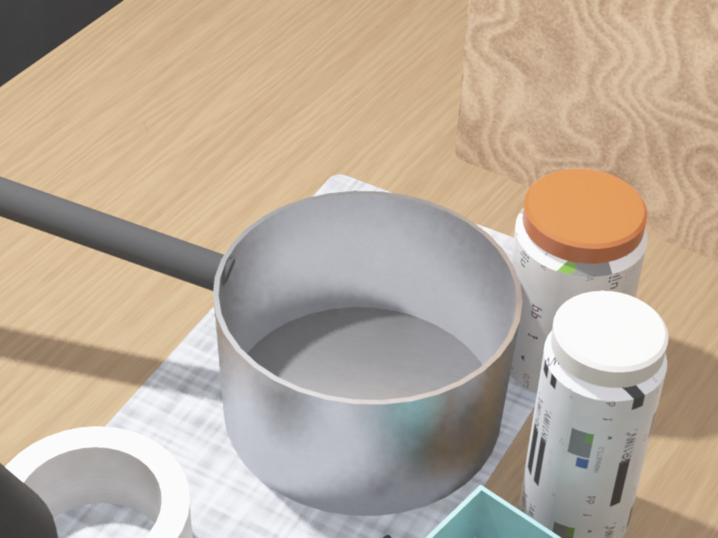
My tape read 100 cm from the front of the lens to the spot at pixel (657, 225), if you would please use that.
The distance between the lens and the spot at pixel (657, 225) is 100 cm.
